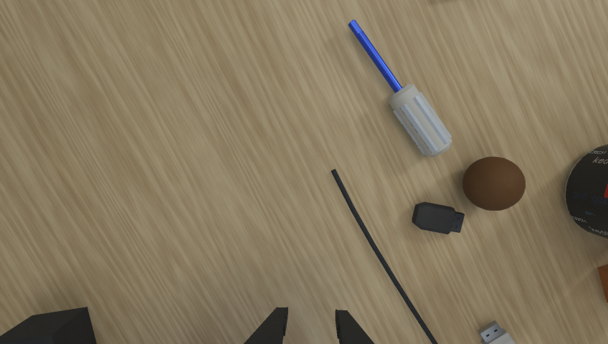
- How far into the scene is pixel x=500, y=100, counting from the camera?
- About 24.4 centimeters.
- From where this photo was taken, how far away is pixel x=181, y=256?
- About 26.1 centimeters.
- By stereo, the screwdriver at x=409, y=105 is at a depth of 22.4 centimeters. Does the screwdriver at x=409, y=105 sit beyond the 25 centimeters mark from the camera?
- No.
